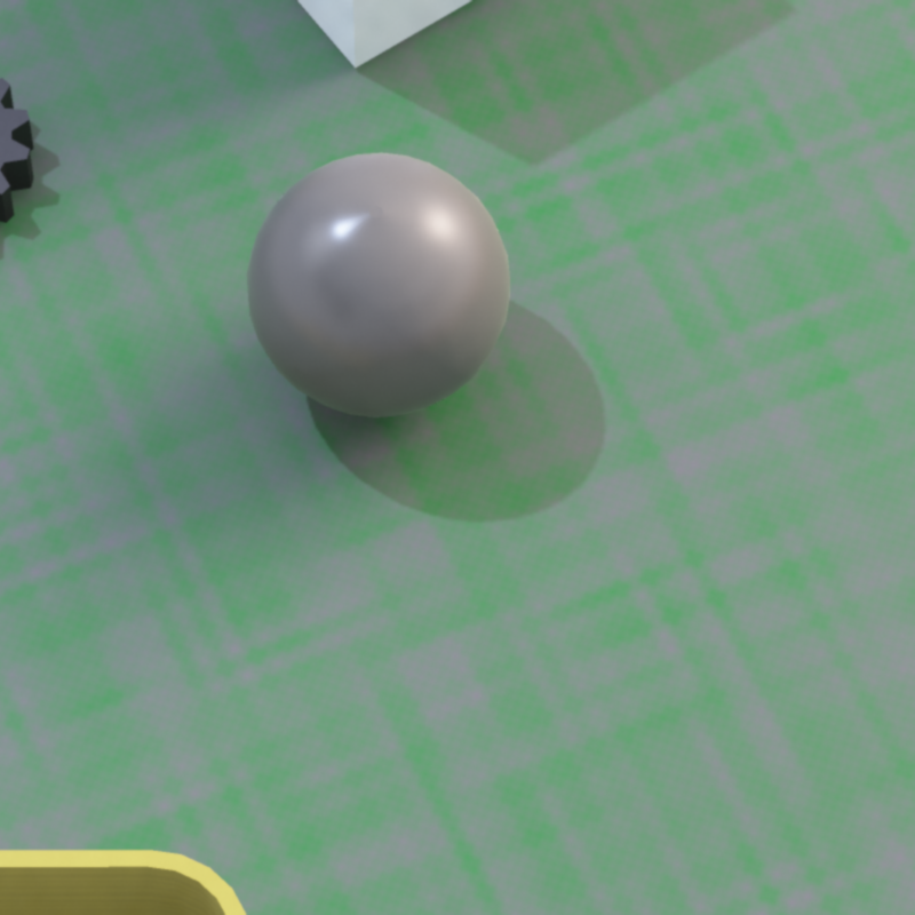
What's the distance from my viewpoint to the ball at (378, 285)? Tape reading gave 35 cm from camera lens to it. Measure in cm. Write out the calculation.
Depth ≈ 35.0 cm (from the question)
There's nothing to calculate: the depth is 35.0 cm.
